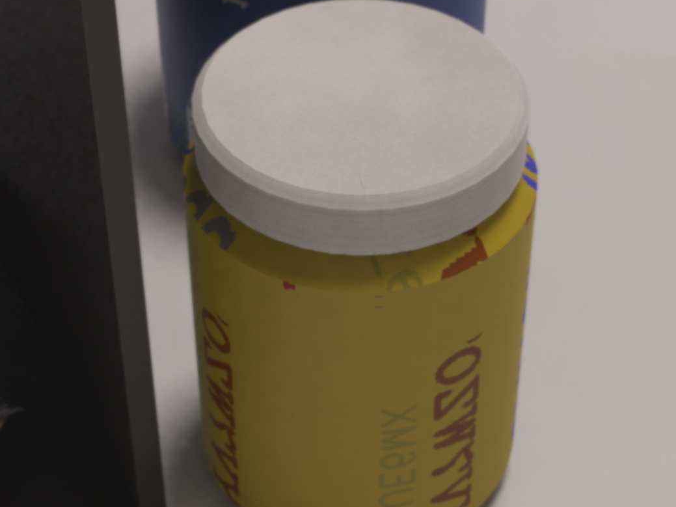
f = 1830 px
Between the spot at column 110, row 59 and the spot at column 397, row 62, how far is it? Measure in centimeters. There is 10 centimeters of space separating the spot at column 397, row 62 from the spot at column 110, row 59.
10

